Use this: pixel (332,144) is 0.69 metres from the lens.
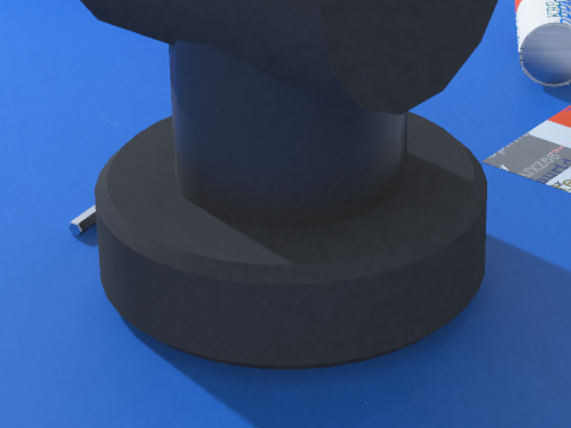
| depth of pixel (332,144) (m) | 0.69 |
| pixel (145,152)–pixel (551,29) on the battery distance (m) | 0.212 |
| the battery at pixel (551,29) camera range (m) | 0.876 |
